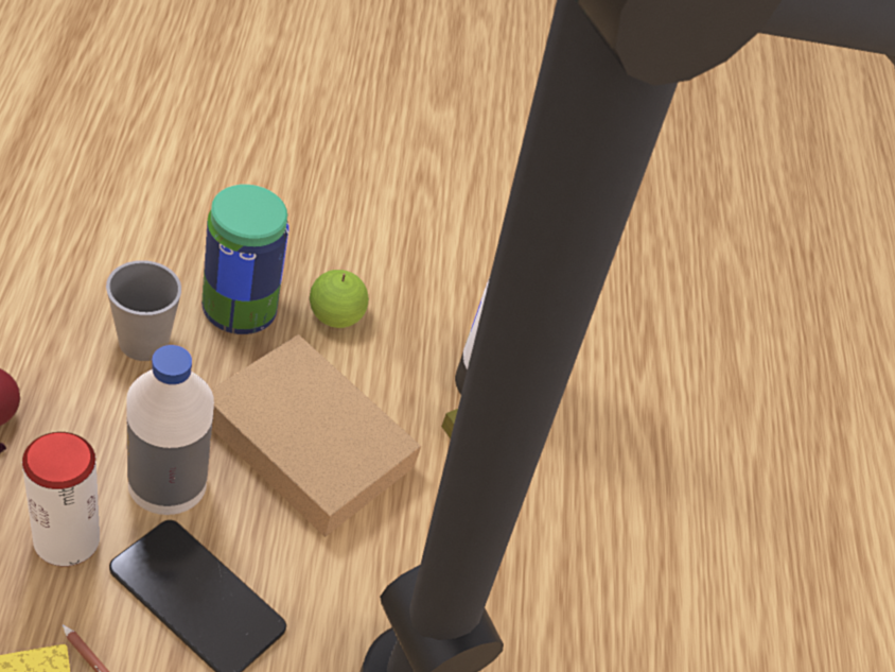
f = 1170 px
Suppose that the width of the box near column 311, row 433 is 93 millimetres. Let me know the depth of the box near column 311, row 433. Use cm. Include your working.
Real span = 9.3 cm (as stated)
Opposite edges: (264, 478), (354, 384)
Apparent span = sqrt((354 - 264)^2 + (478 - 384)^2) = 130 px
Distance = focal length * real span / apparent span = 1170 * 9.3 / 130 = 83.7 cm
